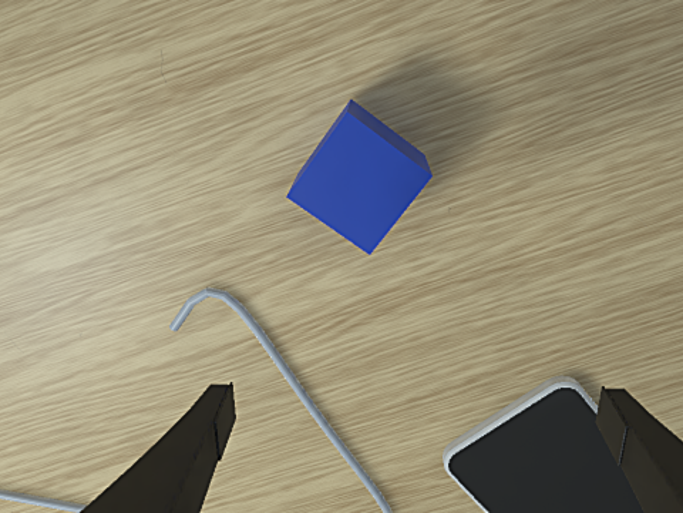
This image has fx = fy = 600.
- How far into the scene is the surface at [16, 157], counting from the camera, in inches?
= 9.9
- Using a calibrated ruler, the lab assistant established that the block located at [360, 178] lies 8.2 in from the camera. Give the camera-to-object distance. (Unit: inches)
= 8.2
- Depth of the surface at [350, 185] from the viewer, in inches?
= 8.2
